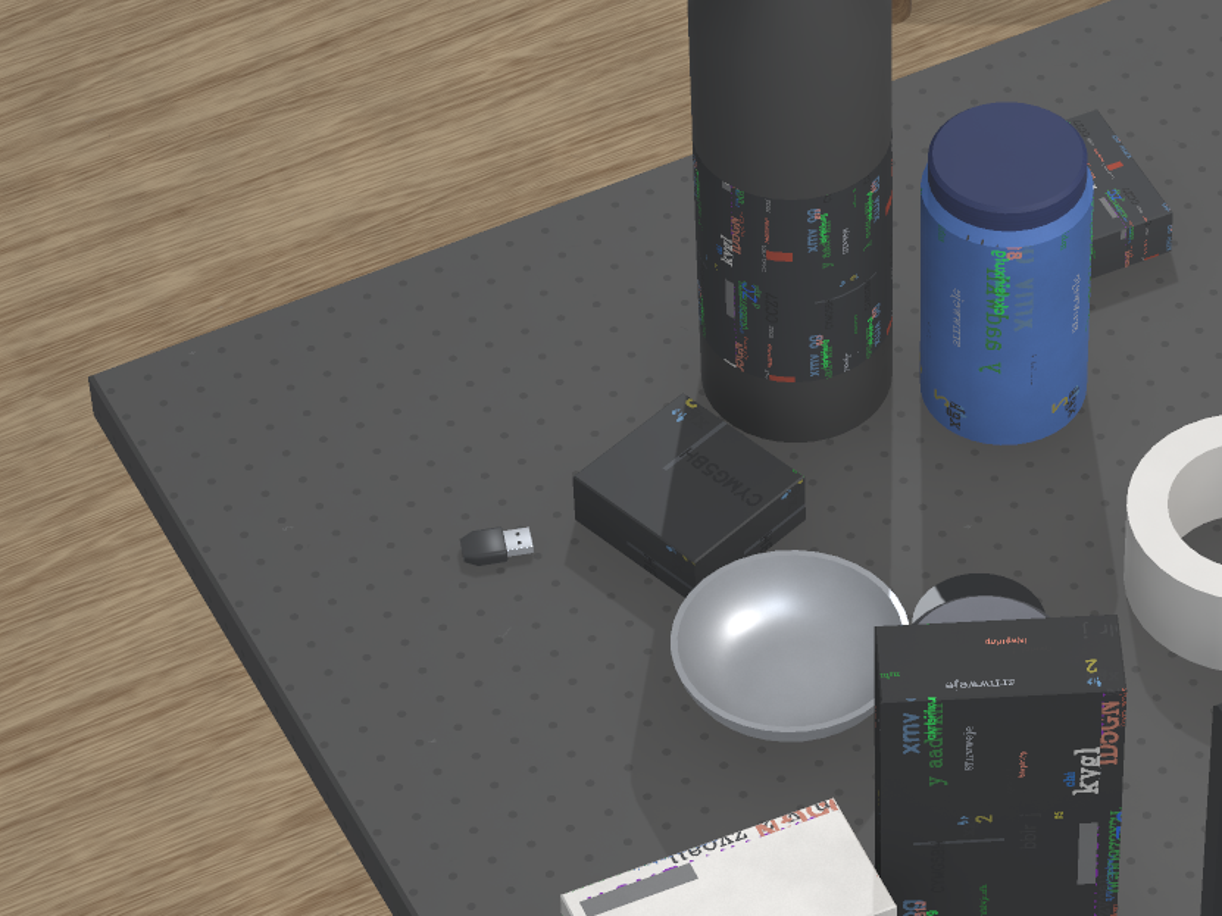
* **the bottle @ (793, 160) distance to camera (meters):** 2.43
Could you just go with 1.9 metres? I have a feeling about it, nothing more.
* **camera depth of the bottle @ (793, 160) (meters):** 2.43
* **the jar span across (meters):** 0.07
